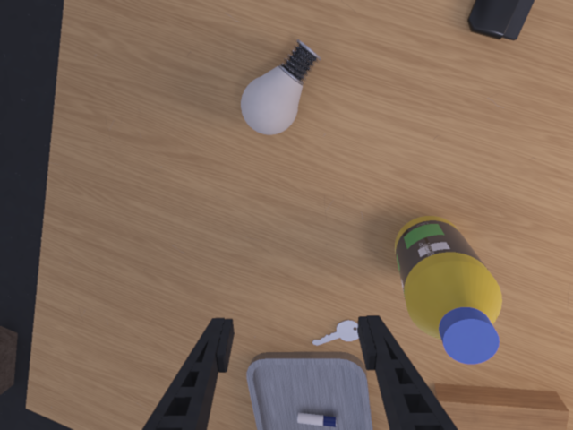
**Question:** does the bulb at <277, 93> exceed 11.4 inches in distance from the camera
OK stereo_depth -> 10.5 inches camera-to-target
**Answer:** nope

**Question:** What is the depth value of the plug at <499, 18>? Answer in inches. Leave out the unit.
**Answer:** 10

